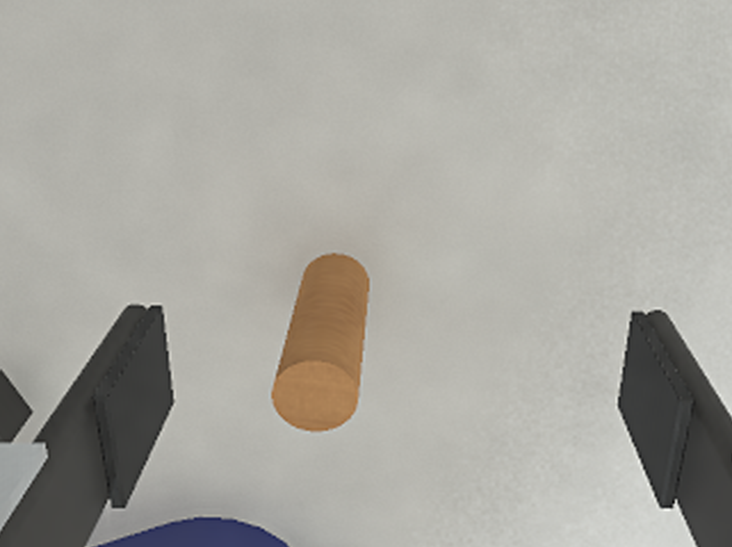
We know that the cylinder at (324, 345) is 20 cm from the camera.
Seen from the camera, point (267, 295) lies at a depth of 25.5 cm.
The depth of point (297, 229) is 24.2 cm.
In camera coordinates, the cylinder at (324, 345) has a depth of 20 cm.
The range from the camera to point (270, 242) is 24.5 cm.
